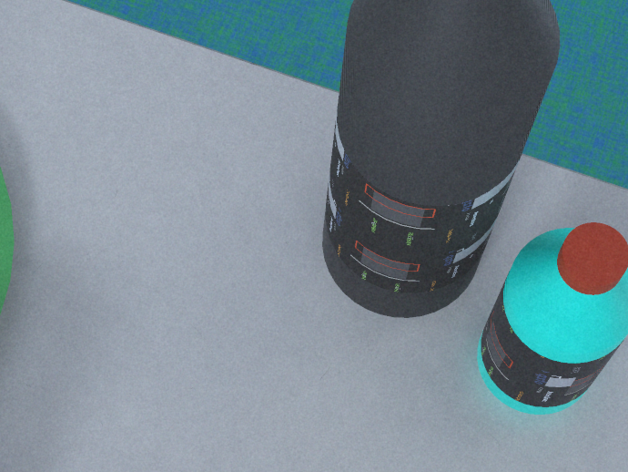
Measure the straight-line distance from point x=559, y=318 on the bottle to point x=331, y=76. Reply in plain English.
In the real scene, point x=559, y=318 on the bottle and point x=331, y=76 are separated by 92.1 centimetres, point to point.
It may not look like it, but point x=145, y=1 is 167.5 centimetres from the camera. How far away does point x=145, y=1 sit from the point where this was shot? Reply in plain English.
Relative to the camera, point x=145, y=1 sits at a depth of 167.5 centimetres.
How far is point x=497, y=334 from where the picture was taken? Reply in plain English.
The range from the camera to point x=497, y=334 is 79.3 centimetres.
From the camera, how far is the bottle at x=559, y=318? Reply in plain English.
The bottle at x=559, y=318 sits 73.3 centimetres from the camera.
